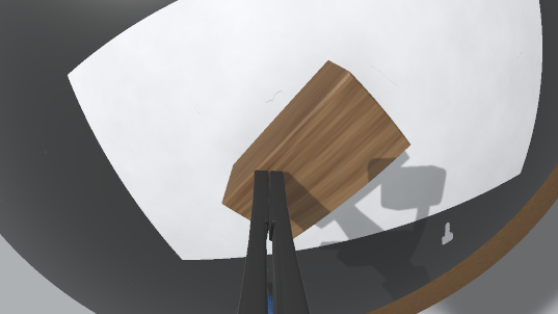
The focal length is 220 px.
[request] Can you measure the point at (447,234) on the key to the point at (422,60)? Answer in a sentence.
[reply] Taking depth into account, the point at (447,234) on the key and the point at (422,60) are 251 millimeters apart.
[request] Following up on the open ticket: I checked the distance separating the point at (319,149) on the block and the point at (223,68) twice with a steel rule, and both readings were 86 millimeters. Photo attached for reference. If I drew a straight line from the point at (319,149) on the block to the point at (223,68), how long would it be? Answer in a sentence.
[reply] In the real scene, the point at (319,149) on the block and the point at (223,68) are separated by 86 millimeters, point to point.
